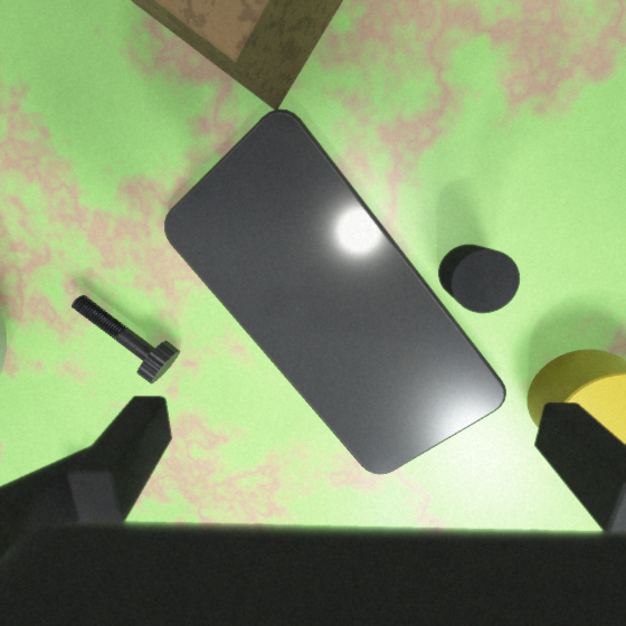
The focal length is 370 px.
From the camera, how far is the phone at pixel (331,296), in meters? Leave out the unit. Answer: 0.153
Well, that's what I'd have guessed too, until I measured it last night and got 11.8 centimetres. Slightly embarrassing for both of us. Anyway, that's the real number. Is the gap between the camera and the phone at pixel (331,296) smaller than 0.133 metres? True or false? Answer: true
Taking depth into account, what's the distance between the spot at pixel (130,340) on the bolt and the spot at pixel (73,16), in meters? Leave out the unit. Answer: 0.102
